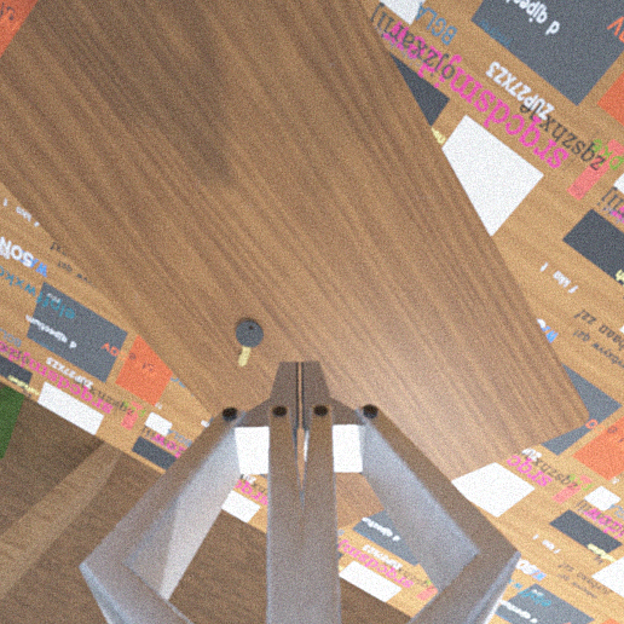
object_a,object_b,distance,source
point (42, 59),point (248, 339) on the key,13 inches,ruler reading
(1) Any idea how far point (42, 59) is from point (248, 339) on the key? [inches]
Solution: Straight line: 13 inches.
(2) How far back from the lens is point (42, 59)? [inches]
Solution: The camera is 10 inches from point (42, 59).
